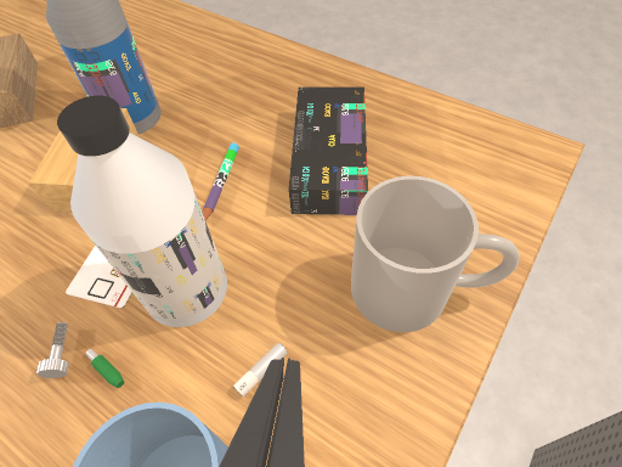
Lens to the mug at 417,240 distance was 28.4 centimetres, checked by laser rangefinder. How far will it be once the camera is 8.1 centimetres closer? 20.3 centimetres.
